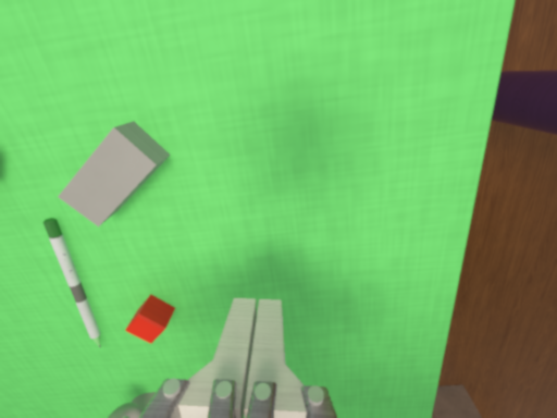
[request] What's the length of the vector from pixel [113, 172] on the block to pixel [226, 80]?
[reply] roughly 8.1 cm
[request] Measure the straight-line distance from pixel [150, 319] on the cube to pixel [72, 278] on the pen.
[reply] I get 6.7 cm.
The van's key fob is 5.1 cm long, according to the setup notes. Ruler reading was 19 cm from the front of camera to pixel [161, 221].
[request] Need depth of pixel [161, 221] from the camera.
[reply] 19 cm.
